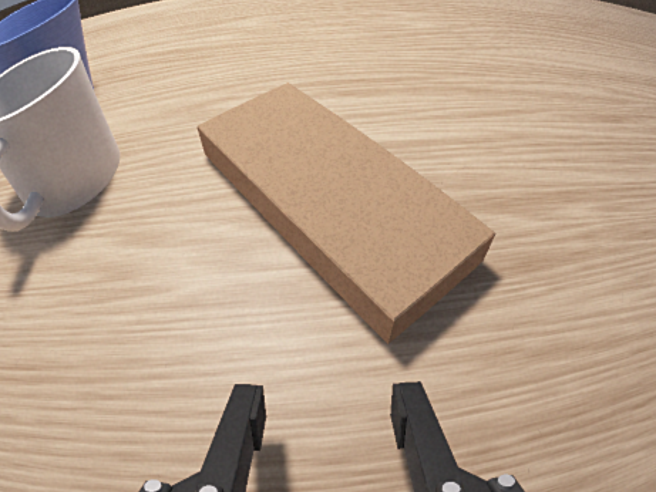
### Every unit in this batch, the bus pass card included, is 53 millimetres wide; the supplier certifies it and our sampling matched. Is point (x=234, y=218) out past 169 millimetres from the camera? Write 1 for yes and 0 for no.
1

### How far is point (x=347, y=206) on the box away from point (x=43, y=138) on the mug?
approximately 168 millimetres

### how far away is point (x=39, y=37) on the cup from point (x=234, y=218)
approximately 205 millimetres

